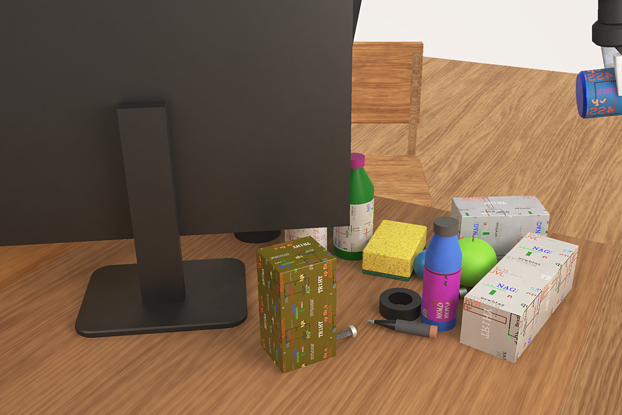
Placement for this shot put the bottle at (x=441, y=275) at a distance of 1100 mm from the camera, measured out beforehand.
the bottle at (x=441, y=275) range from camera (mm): 1100
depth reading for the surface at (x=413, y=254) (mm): 1281
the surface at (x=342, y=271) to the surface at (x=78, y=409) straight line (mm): 529
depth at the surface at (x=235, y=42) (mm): 1064
